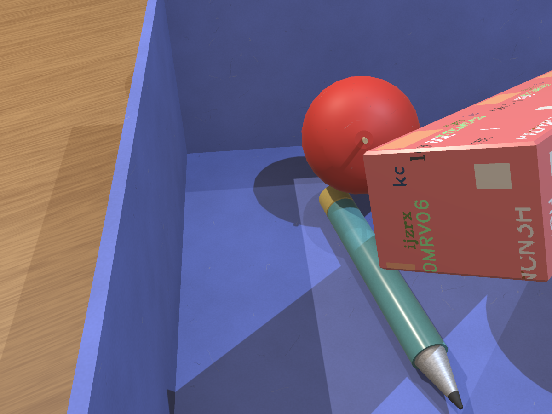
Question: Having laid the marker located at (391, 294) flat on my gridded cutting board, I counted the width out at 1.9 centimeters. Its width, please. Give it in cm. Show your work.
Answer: Physical size ≈ 1.9 cm (as stated)
No estimate is needed, so the answer is 1.9 cm.
